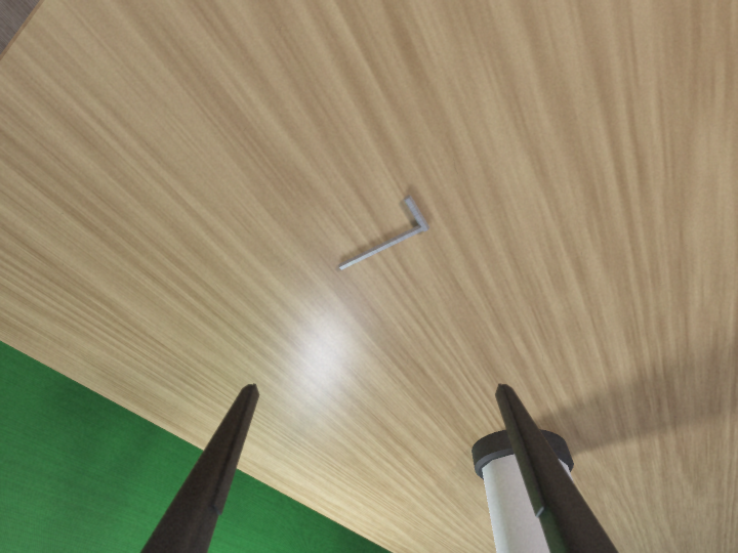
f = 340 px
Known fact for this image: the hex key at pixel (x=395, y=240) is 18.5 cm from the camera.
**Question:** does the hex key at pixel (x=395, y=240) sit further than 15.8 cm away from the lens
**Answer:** yes

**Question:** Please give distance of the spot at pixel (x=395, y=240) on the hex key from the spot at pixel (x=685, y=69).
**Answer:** The straight-line distance between the spot at pixel (x=395, y=240) on the hex key and the spot at pixel (x=685, y=69) is 13.6 cm.

